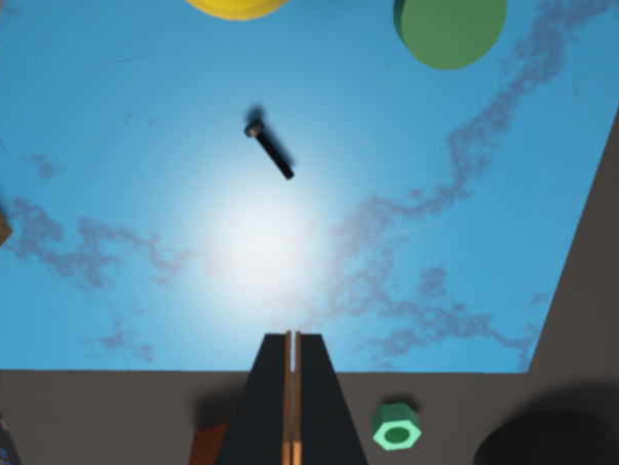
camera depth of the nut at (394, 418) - 12.7 inches
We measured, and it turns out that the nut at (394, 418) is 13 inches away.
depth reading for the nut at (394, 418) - 13 inches
